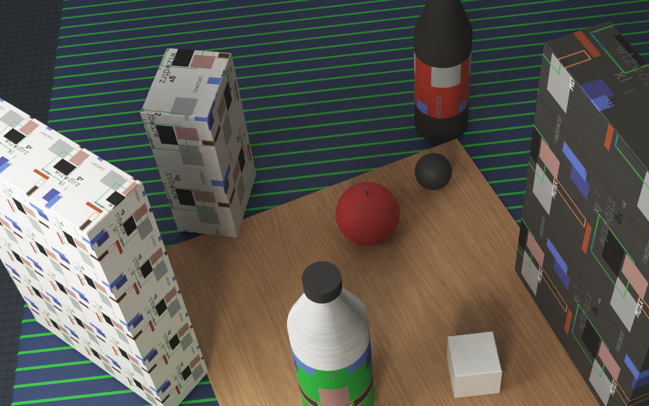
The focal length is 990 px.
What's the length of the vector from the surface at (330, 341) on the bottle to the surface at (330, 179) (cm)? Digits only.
34

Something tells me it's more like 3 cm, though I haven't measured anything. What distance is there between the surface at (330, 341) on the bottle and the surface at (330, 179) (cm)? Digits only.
34

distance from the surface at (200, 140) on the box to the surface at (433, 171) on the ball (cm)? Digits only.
25.4

